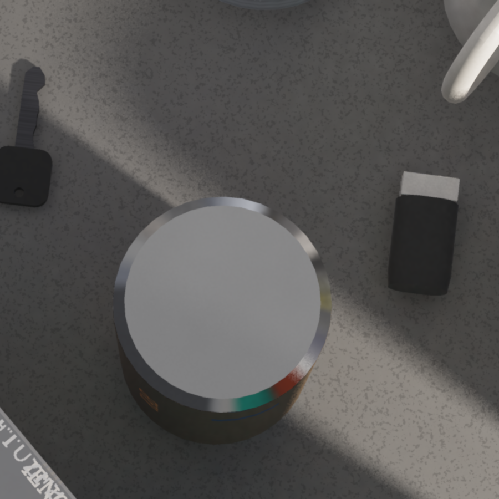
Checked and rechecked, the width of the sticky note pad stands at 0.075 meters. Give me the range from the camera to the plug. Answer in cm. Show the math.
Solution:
Real span ≈ 4.6 cm
Edges: (417, 293), (430, 174)
Span in the image = √((430 − 417)² + (293 − 174)²) = 120 px
Focal length ≈ 1970 px
Depth = focal length × real span ÷ span in the image = 1970 × 4.6 ÷ 120 = 75.5 cm
